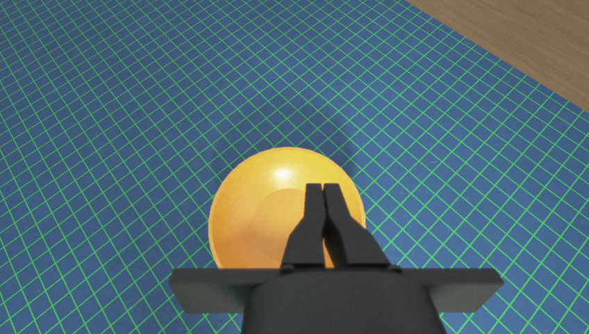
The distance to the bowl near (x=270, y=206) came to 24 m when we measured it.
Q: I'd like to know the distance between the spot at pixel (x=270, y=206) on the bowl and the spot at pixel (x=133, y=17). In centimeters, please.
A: About 35 centimeters, straight-line.
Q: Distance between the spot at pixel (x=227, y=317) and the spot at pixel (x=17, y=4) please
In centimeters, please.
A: 55 centimeters or so.
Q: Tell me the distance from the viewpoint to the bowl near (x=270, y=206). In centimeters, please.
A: That 24 m doesn't fit this picture. I'd estimate 24 centimeters.
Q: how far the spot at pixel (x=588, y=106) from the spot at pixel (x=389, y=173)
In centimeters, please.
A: I get 164 centimeters.
